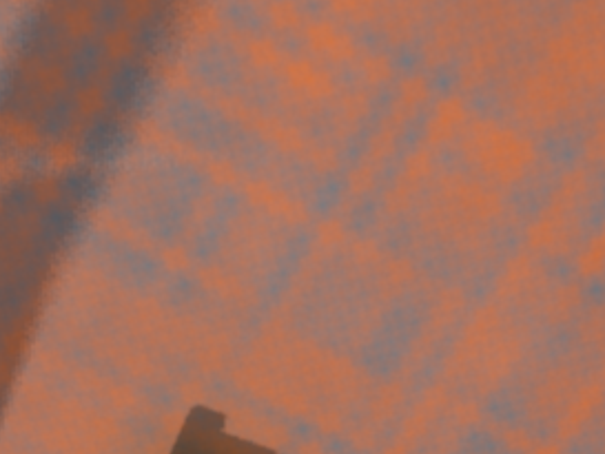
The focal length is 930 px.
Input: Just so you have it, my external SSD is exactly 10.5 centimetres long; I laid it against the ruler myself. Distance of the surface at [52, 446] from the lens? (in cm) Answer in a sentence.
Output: The depth is 12 centimetres.
